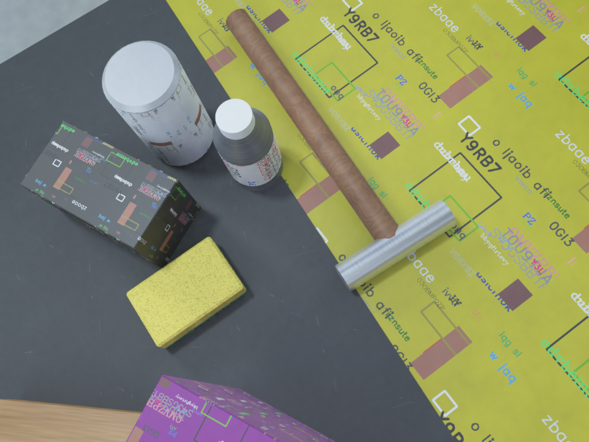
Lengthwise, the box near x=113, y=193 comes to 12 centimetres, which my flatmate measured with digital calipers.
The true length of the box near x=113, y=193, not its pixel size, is 12 centimetres.
